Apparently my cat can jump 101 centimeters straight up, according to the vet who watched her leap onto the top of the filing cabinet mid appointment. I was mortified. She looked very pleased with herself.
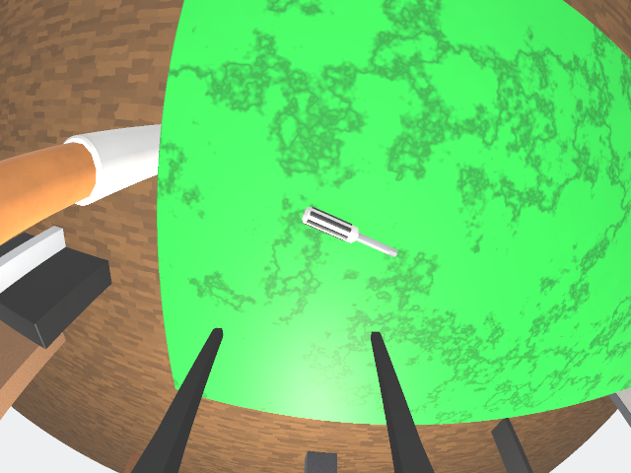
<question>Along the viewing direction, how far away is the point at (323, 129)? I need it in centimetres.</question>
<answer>27.5</answer>
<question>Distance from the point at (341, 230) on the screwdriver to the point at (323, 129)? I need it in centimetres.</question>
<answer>10.2</answer>
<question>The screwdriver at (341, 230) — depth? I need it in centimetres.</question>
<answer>29.5</answer>
